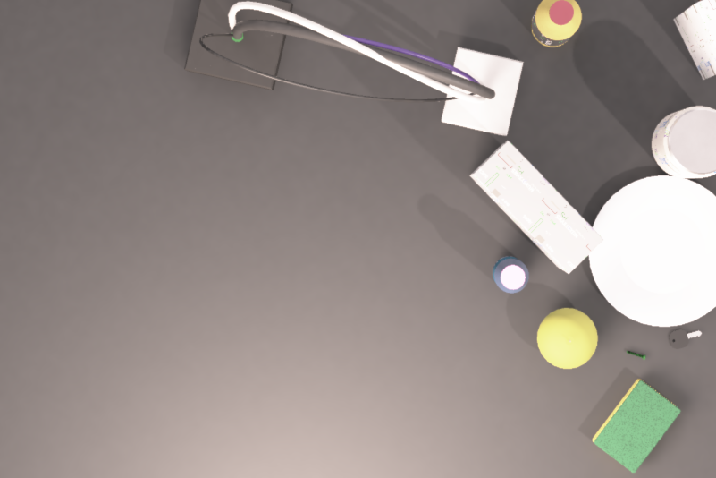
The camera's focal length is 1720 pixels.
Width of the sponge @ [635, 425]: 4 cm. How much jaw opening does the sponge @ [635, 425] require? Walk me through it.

Actual size = 4.0 cm (as stated)
Answer: 4.0 cm
